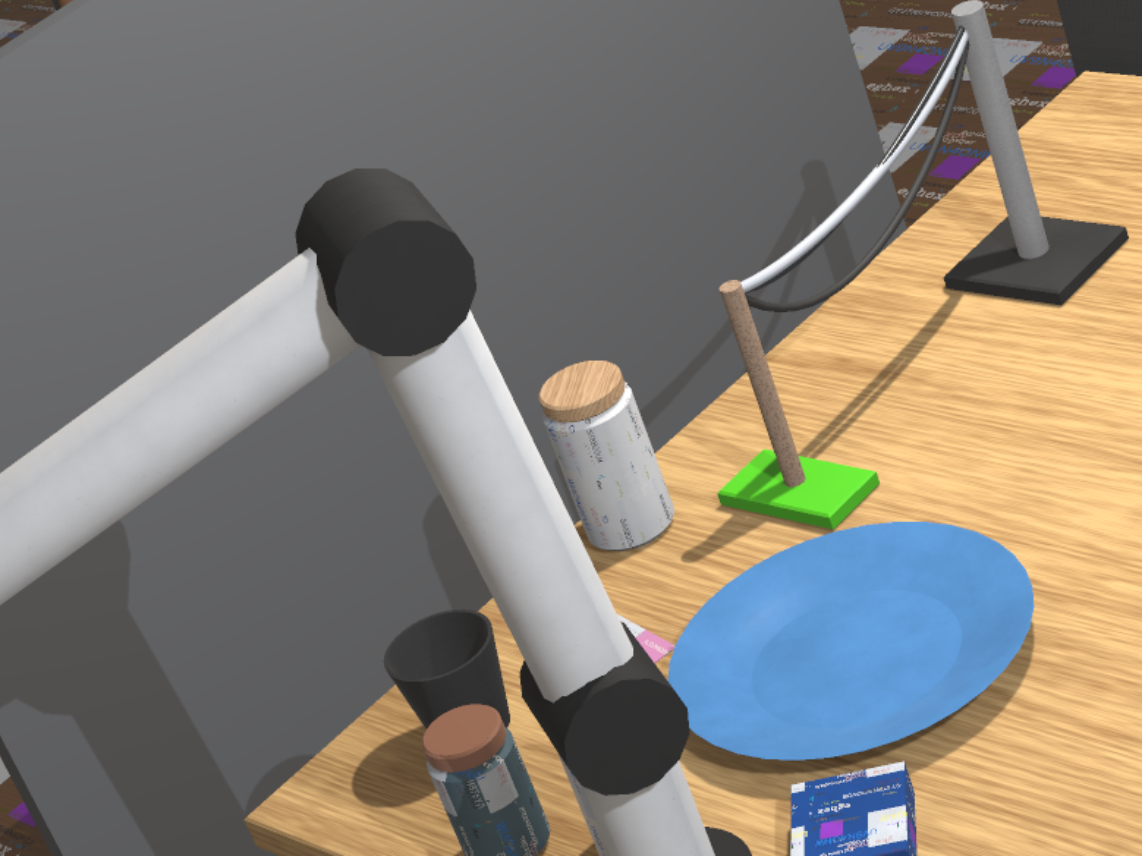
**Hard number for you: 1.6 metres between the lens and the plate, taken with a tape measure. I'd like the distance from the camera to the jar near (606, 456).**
1.71 metres

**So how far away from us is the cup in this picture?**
1.65 metres

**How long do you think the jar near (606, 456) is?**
0.11 metres

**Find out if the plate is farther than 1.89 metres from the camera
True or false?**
false

